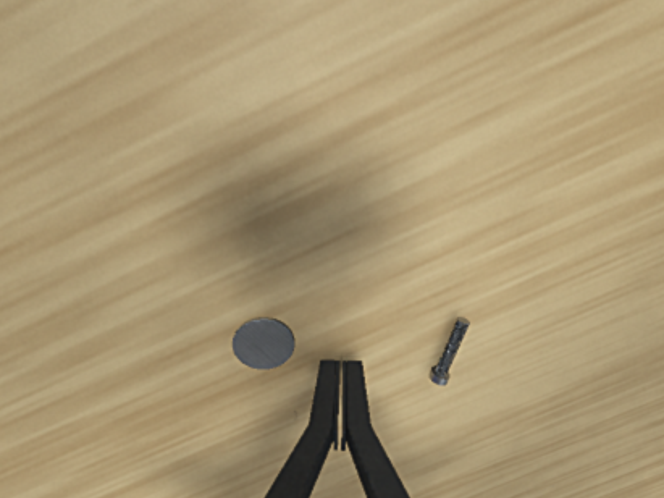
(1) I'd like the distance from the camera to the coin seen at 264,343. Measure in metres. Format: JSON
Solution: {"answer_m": 0.122}
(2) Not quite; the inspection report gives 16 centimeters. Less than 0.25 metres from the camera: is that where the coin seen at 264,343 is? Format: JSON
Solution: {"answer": true}
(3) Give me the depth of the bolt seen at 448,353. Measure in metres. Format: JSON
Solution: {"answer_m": 0.168}
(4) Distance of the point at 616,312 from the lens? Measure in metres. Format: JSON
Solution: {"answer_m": 0.178}
